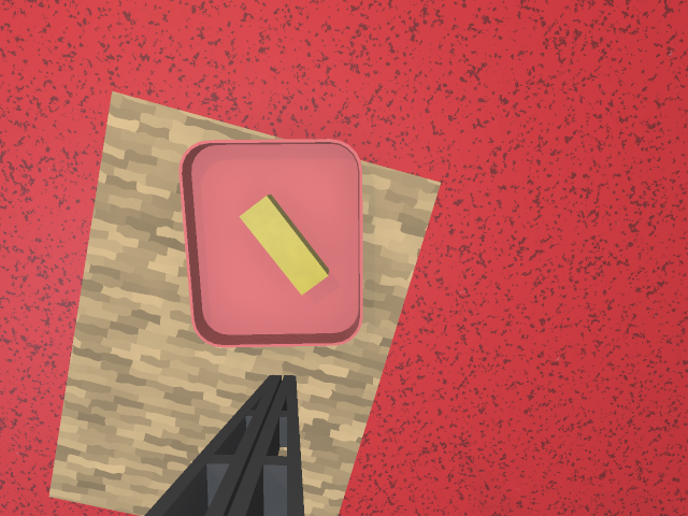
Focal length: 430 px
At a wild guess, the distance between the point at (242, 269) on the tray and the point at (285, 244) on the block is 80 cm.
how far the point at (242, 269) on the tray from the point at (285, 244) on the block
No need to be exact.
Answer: 6 cm
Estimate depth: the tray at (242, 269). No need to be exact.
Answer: 39 cm
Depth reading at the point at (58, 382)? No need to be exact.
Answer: 41 cm
